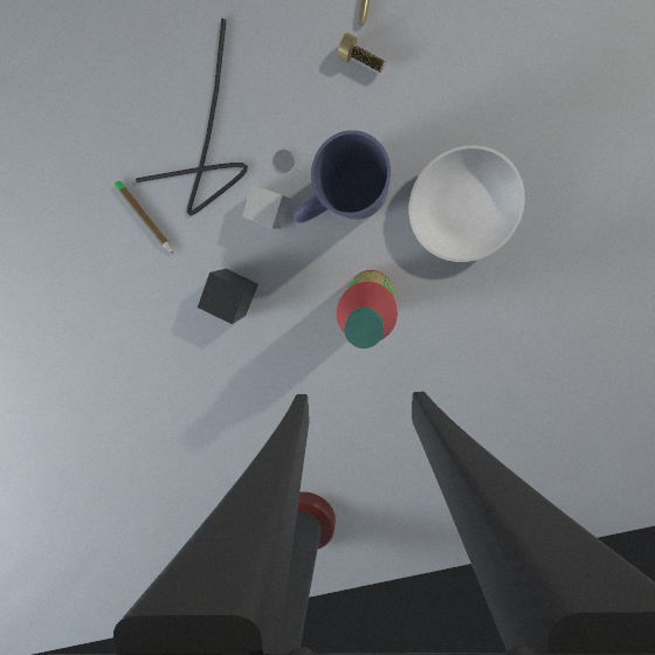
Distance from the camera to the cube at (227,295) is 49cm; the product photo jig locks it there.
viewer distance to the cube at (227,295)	49cm
